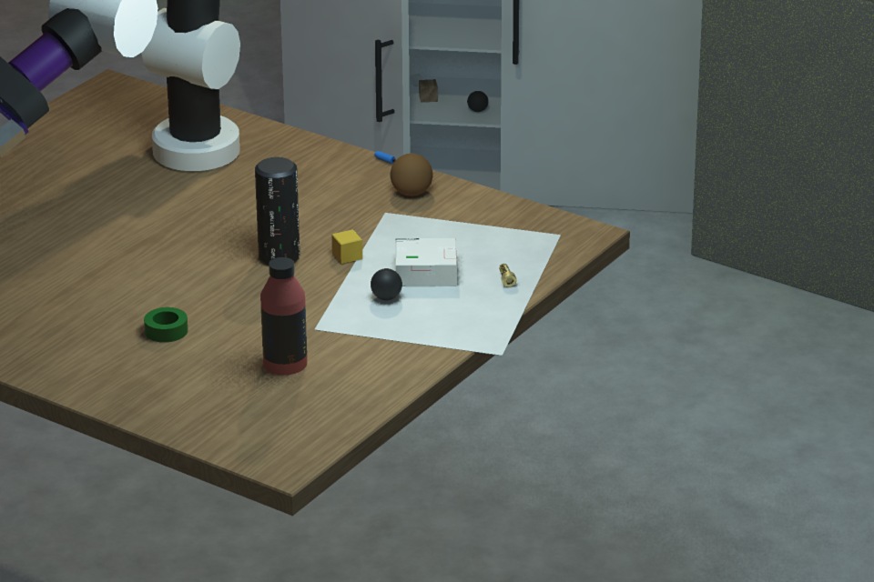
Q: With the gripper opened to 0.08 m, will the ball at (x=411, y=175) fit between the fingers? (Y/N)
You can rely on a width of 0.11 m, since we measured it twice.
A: N
